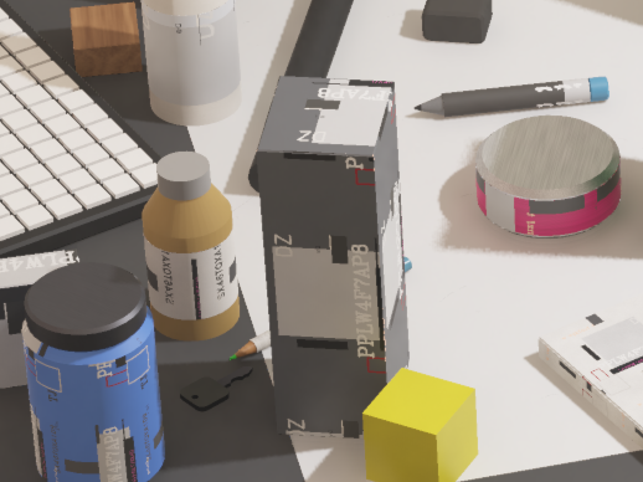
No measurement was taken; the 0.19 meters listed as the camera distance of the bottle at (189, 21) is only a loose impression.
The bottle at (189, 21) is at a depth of 2.99 meters.
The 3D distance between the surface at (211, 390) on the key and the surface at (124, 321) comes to 0.14 meters.
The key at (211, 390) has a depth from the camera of 2.81 meters.
